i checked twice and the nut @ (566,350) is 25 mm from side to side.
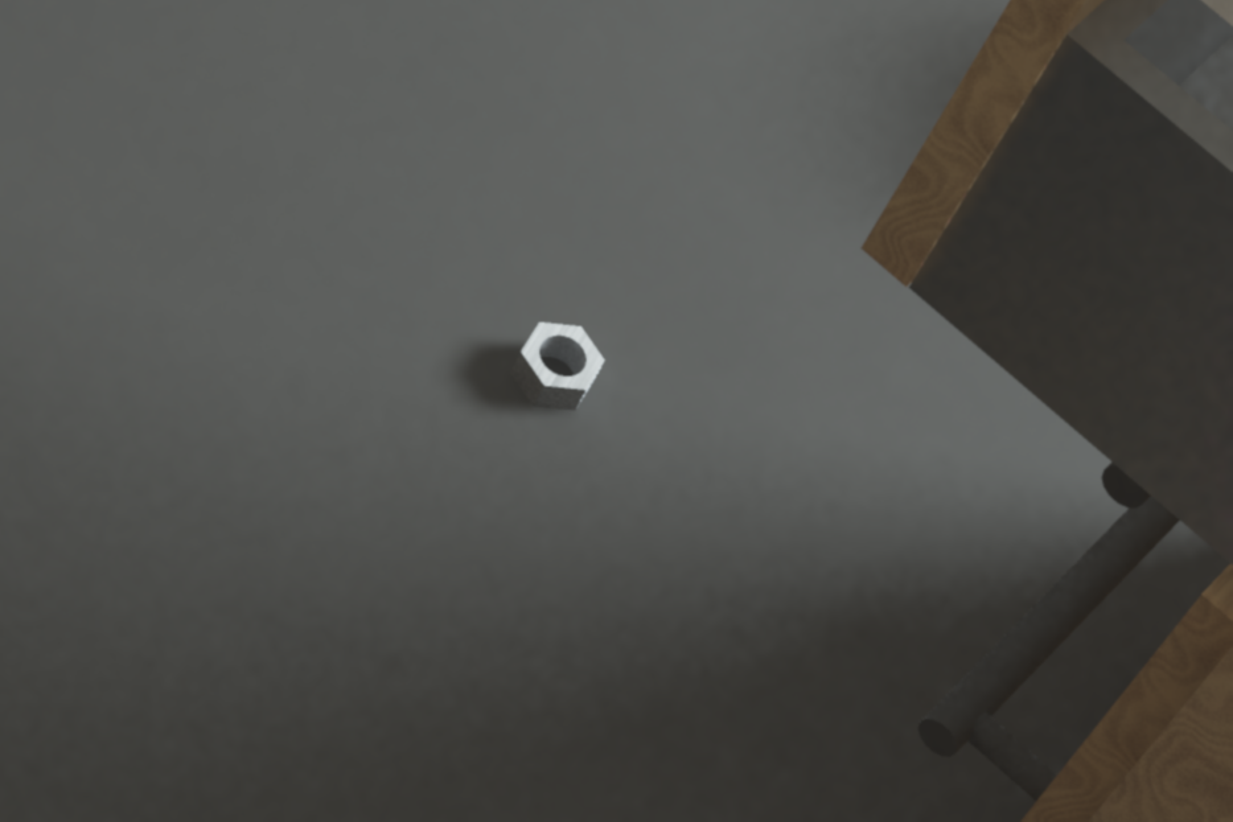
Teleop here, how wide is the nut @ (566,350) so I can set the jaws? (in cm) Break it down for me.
Physical size = 2.5 cm (from the question)
No estimate is needed, so the answer is 2.5 cm.
